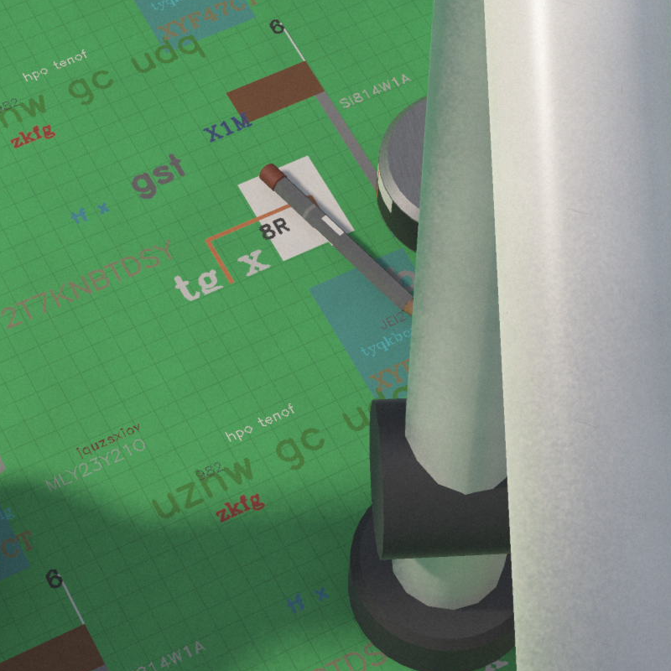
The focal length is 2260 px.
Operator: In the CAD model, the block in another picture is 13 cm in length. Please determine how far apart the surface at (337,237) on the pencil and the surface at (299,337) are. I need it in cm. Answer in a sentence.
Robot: A straight line from the surface at (337,237) on the pencil to the surface at (299,337) would be 5 cm long.
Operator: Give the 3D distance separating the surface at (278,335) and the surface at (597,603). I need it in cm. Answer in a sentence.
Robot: Taking depth into account, the surface at (278,335) and the surface at (597,603) are 53 cm apart.
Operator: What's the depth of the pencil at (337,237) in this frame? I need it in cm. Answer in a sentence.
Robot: The pencil at (337,237) has a depth from the camera of 108 cm.
